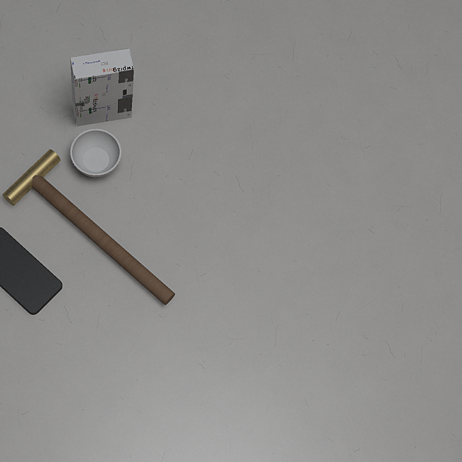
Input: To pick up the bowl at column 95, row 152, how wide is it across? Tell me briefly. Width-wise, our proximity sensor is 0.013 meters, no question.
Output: 0.08 meters or so.
